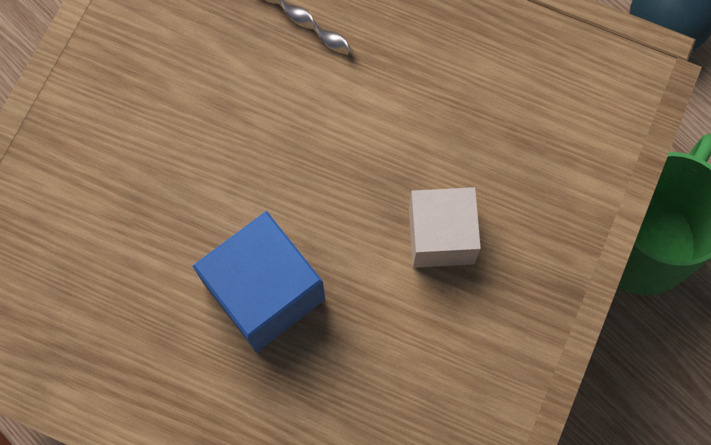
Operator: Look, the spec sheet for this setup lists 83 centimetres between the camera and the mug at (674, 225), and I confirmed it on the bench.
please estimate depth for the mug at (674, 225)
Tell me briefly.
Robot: 83 centimetres.
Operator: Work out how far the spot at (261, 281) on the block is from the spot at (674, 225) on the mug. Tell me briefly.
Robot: I get 44.7 centimetres.
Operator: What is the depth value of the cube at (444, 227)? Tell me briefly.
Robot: 50.8 centimetres from the camera.
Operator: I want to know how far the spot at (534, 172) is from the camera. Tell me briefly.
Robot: Depth: 54.7 centimetres.
